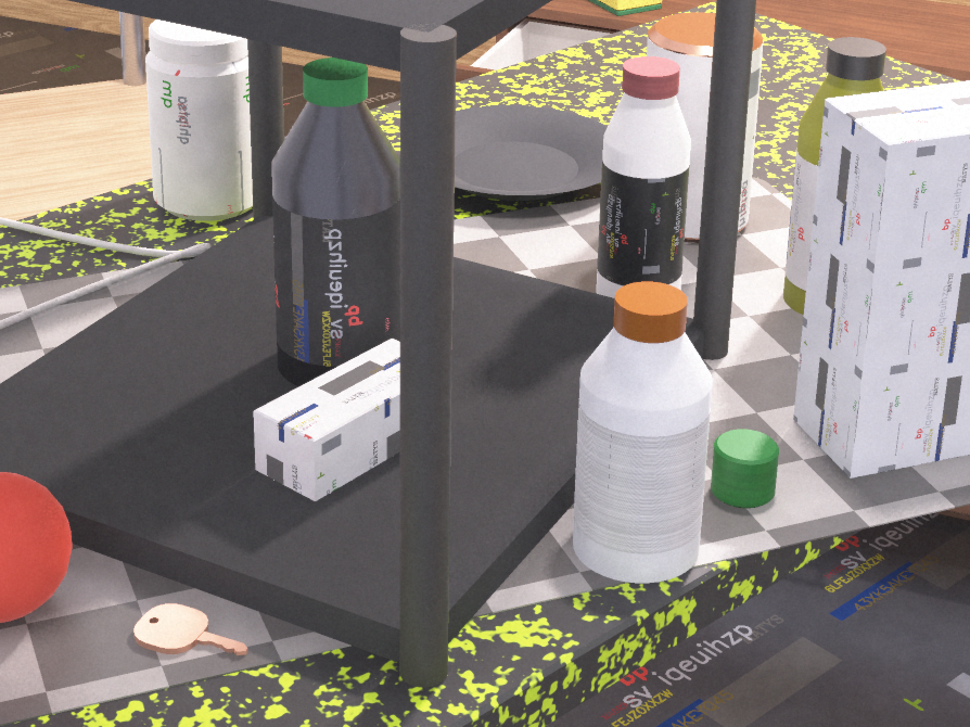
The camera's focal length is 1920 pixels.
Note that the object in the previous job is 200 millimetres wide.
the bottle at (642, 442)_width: 54 millimetres.
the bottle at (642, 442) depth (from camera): 790 millimetres.
